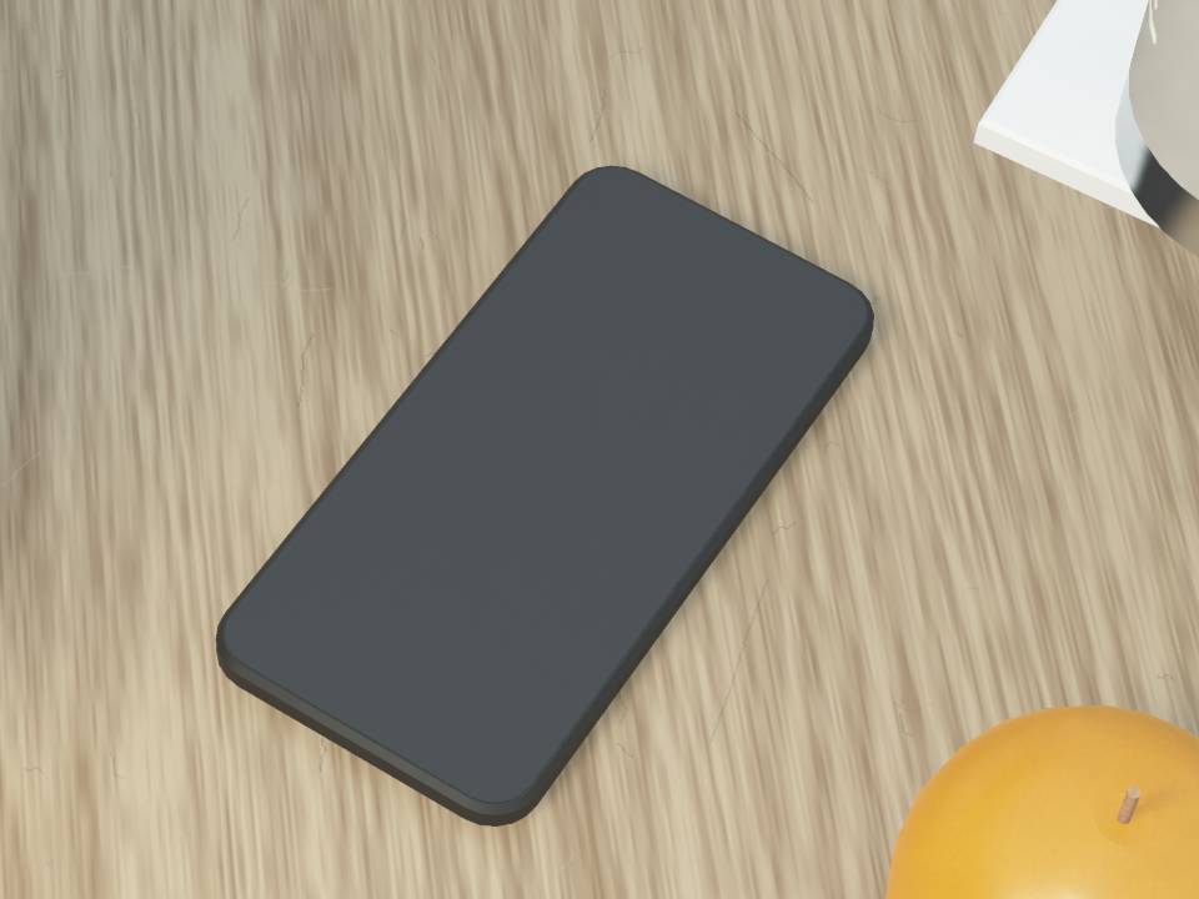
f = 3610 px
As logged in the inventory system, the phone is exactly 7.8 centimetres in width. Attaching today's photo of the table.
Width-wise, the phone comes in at 7.8 centimetres.
